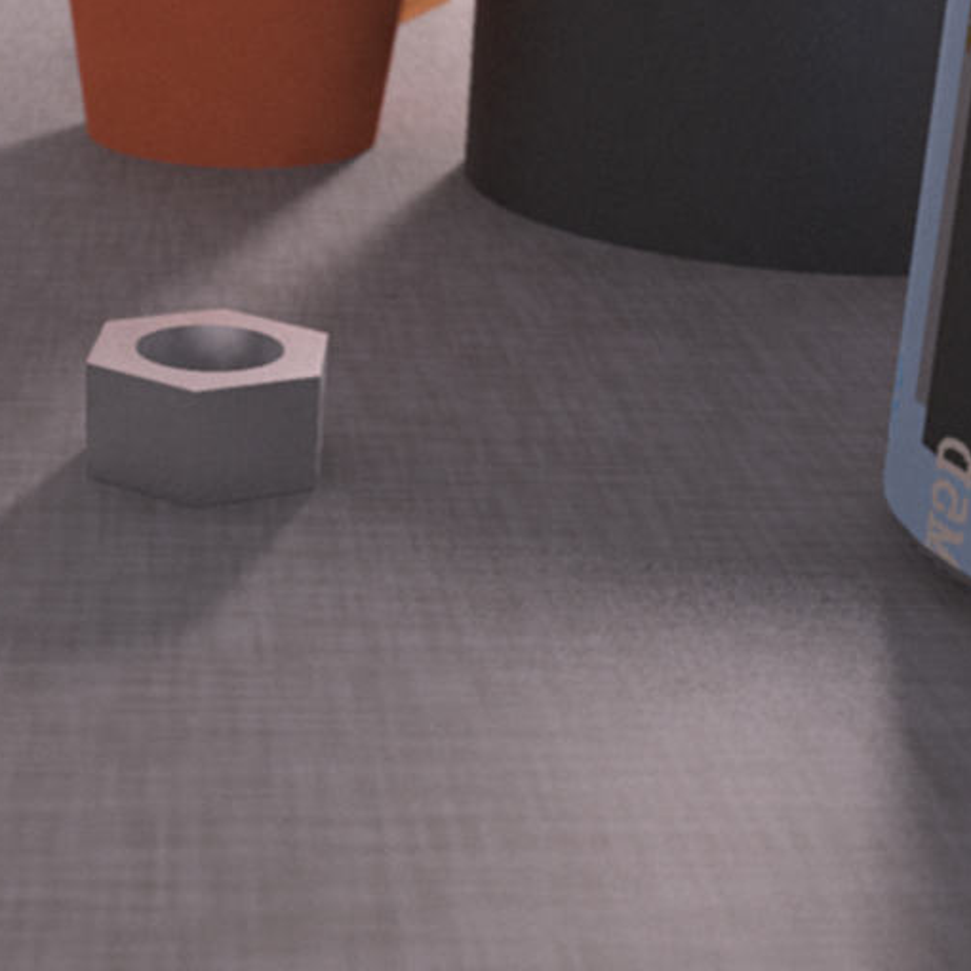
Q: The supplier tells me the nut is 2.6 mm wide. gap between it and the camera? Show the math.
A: 2.6 mm can't be right, so I'll go by the picture.
Actual span ≈ 2.6 cm
Edge pixels: (86, 408), (322, 408)
Span in pixels = 322 - 86 = 236 px
Focal length ≈ 2160 px
Distance from the camera = focal length * actual span / span in pixels = 2160 * 2.6 / 236 = 23.8 cm
